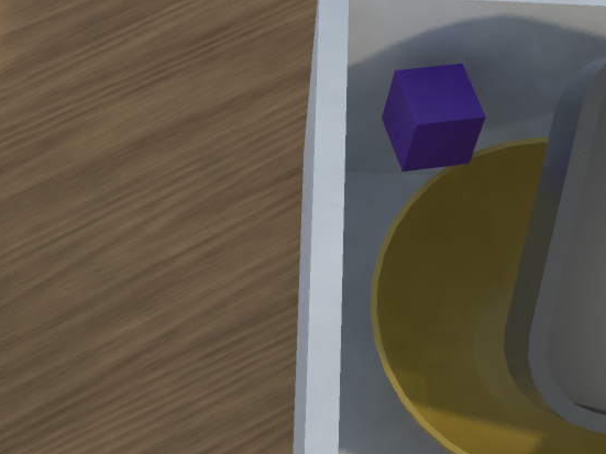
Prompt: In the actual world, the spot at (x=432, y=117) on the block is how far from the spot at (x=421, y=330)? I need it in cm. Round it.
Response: 12 cm.

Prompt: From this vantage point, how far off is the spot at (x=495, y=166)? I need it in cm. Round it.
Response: 86 cm.

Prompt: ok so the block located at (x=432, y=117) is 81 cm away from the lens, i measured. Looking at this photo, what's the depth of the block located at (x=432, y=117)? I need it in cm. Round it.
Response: 81 cm.

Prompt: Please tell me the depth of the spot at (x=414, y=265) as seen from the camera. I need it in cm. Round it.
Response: 86 cm.

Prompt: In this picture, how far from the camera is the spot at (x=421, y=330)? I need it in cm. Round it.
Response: 86 cm.

